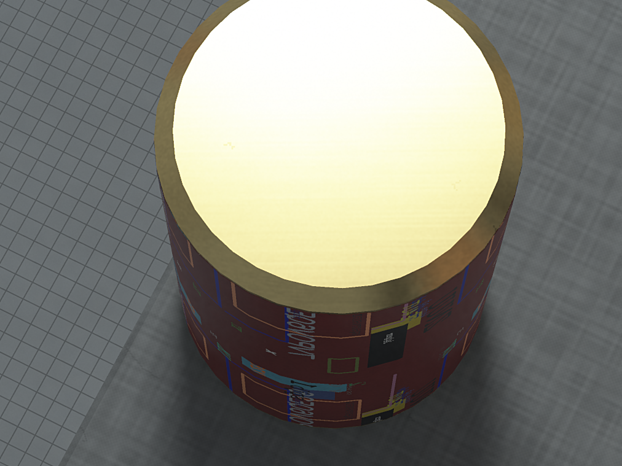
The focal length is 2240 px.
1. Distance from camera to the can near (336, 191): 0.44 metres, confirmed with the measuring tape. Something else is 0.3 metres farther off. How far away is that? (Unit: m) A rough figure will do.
0.74
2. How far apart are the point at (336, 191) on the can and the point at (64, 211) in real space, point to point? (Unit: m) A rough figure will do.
0.89
